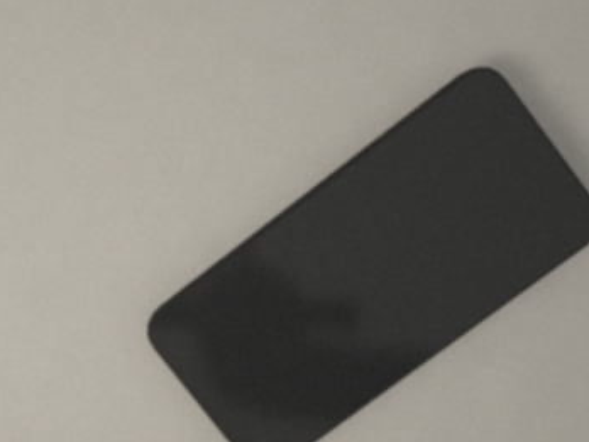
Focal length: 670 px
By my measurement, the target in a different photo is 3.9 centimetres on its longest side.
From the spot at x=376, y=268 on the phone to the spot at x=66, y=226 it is 11.8 centimetres.
